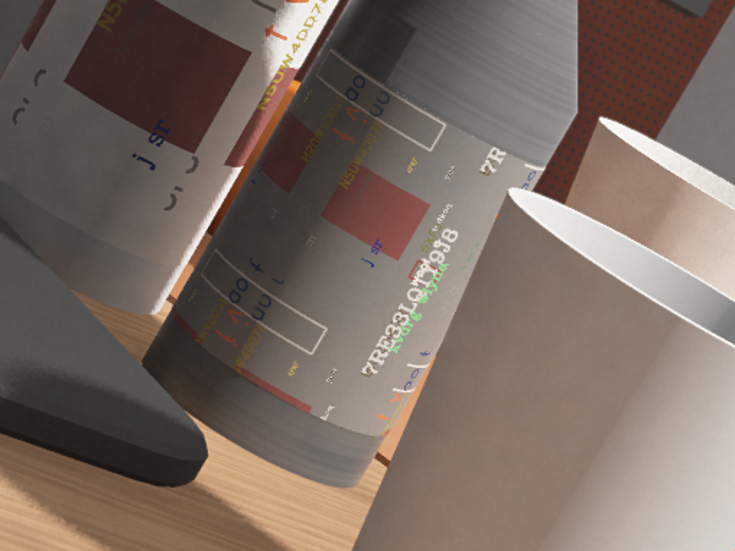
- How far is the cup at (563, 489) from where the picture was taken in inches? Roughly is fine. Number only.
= 22
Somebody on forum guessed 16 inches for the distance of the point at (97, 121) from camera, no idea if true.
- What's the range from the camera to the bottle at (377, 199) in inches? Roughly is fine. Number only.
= 27
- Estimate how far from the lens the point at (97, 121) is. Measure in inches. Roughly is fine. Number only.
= 30
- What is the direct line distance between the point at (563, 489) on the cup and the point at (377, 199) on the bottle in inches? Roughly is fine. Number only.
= 6
